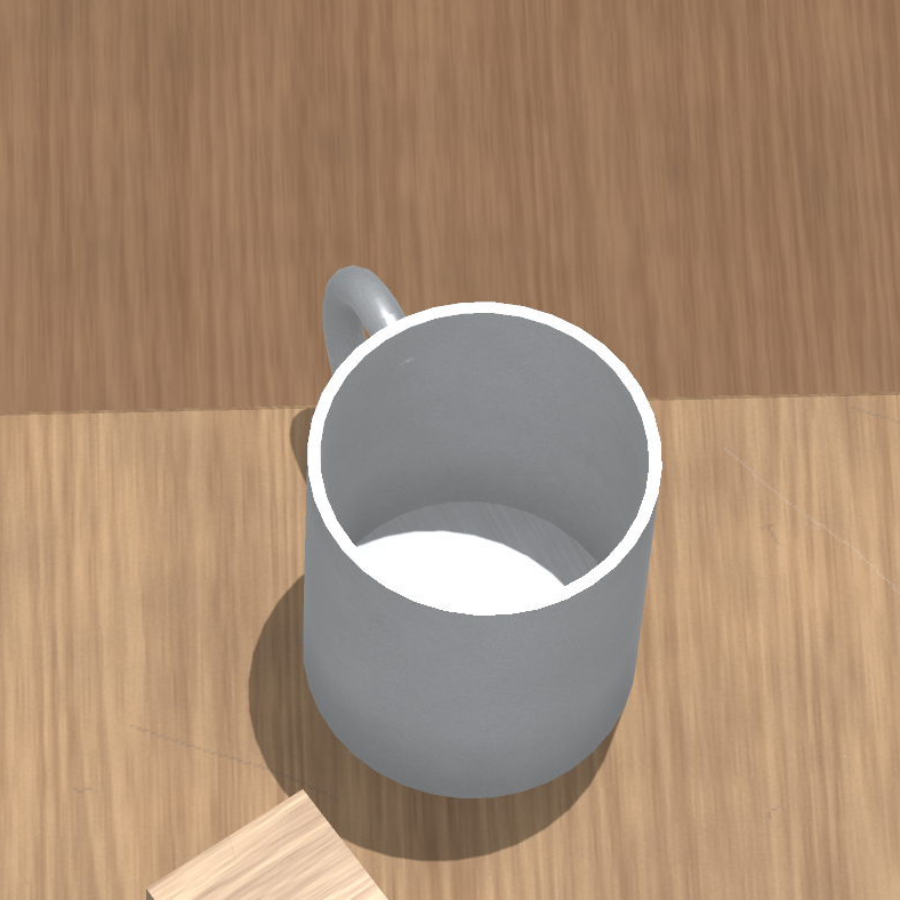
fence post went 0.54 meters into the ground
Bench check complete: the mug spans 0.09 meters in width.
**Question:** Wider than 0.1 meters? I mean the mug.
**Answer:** no

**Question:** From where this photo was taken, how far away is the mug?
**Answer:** The depth is 1.76 meters.

